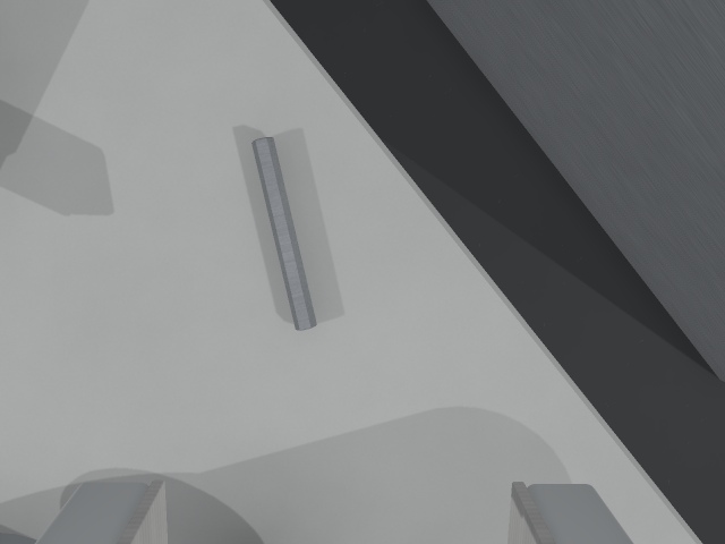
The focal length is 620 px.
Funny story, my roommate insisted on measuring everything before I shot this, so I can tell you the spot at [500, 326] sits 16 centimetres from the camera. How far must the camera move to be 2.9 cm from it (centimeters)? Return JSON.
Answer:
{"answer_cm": 13.1}
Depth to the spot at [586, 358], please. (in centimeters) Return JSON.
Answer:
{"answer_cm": 81.3}
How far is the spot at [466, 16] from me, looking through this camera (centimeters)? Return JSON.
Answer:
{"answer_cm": 69.4}
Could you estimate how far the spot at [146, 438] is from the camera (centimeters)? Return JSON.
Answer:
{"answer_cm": 16.2}
